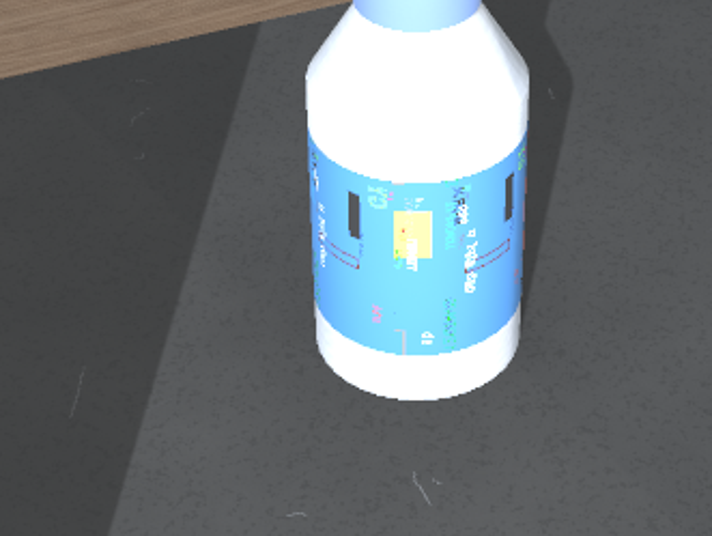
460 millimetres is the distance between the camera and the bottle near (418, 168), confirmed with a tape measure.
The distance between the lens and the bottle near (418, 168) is 460 millimetres.
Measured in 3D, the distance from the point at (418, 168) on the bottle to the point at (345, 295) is 45 millimetres.
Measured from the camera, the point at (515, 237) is 489 millimetres away.
